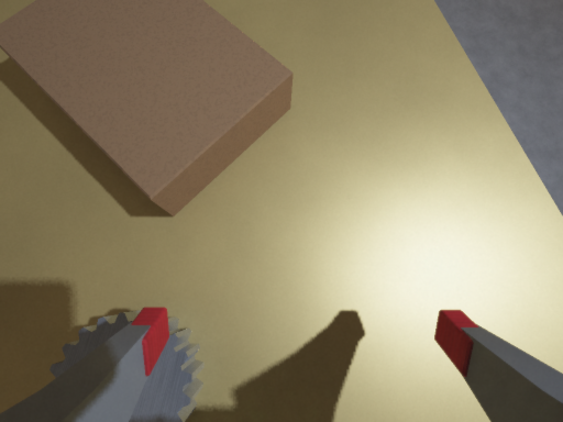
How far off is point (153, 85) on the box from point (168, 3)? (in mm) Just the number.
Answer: 44
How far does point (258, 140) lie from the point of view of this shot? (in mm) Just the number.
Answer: 153
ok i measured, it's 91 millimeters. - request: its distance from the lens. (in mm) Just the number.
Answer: 91
